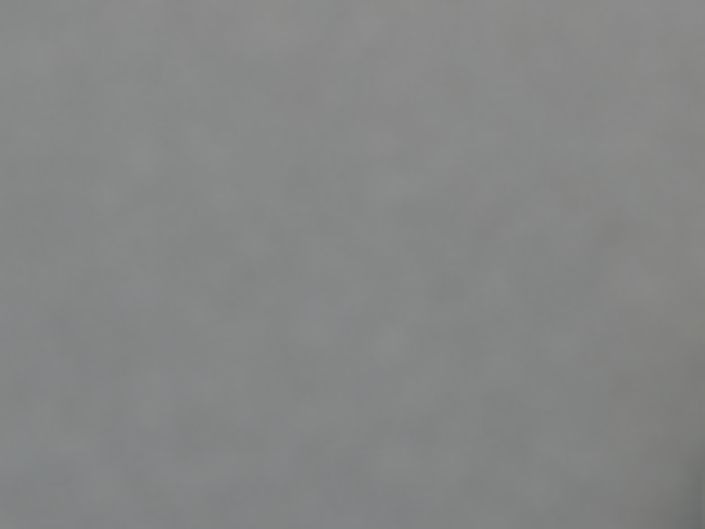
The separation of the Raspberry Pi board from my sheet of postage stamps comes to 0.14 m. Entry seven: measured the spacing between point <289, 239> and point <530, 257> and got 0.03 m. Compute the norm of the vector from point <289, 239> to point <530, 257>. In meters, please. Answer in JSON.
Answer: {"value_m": 0.03}
